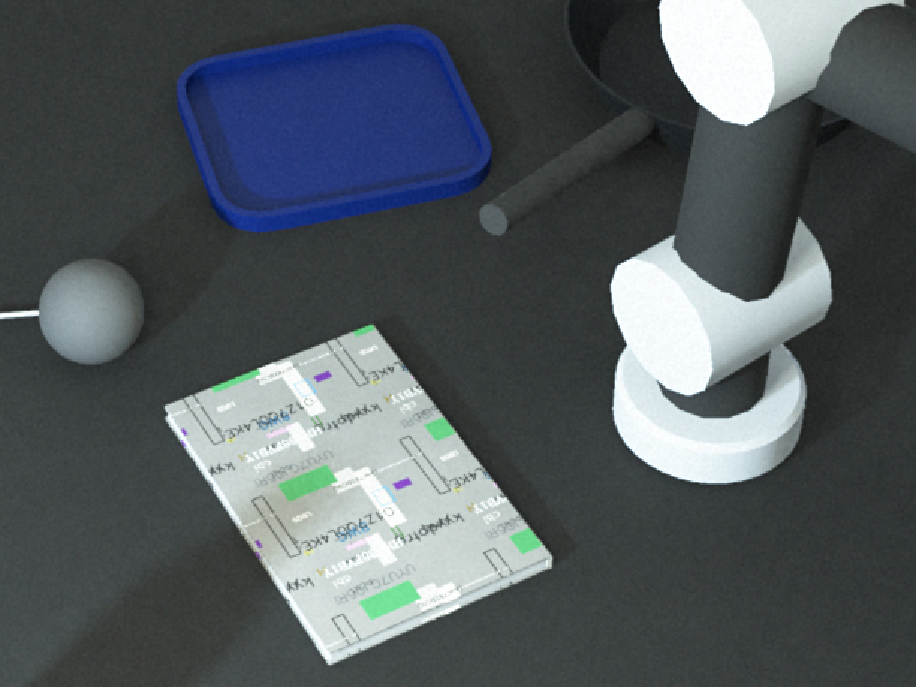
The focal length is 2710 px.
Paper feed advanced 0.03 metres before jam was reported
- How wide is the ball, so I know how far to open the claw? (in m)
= 0.06
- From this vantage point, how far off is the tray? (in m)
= 1.89
